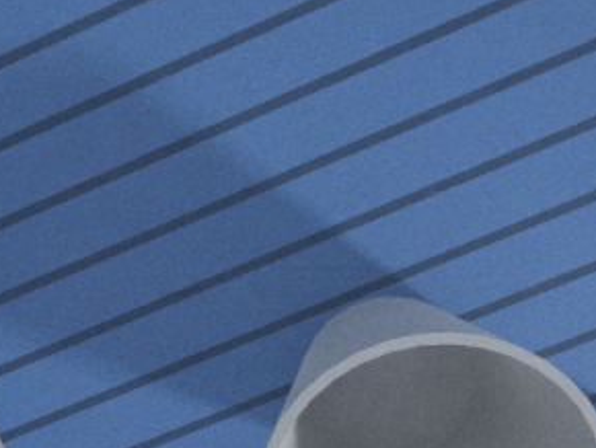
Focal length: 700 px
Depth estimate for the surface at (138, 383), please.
~25.2 centimetres.
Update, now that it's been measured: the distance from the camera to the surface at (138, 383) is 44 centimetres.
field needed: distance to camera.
44 centimetres.
